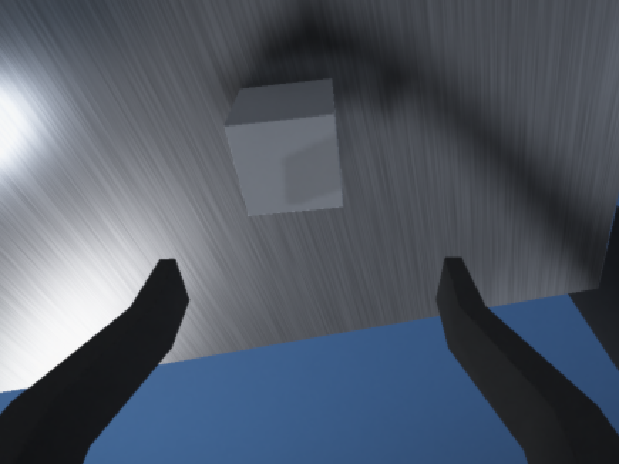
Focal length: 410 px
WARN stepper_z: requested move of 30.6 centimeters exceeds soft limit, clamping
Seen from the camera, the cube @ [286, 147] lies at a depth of 16 centimeters.
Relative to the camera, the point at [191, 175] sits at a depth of 21.6 centimeters.
